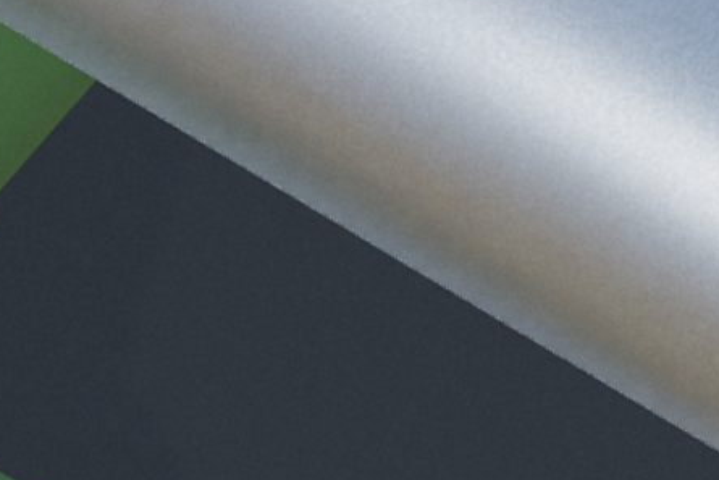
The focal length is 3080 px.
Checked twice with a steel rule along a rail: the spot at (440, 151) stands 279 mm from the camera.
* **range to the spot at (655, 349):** 282 mm
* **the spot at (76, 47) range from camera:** 295 mm
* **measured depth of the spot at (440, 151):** 279 mm
